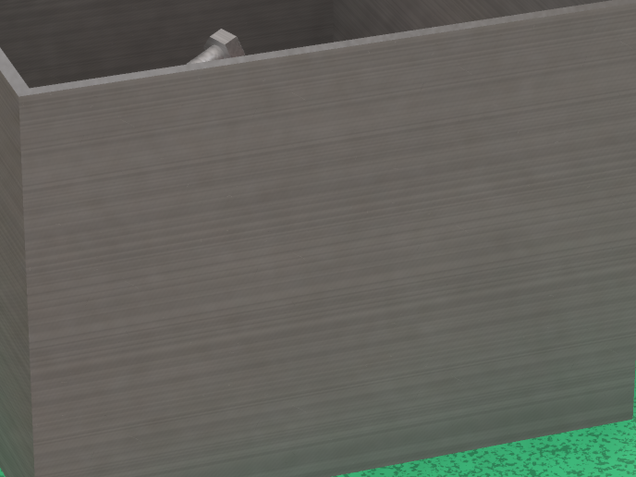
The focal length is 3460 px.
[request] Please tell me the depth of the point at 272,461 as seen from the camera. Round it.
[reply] ~1.6 m
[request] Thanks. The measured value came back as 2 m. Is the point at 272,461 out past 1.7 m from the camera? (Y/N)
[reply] Y
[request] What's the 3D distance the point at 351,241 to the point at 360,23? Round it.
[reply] ~0.5 m
